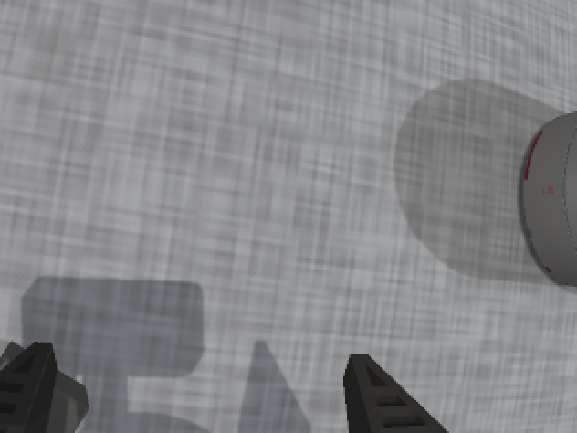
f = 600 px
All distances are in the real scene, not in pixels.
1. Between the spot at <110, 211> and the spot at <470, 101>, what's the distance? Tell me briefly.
About 16.1 centimeters.
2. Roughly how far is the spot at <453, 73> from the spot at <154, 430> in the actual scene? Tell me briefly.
Roughly 19 centimeters in a straight line.
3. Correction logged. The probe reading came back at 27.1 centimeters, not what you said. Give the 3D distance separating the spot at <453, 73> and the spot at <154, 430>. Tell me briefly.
27.1 centimeters
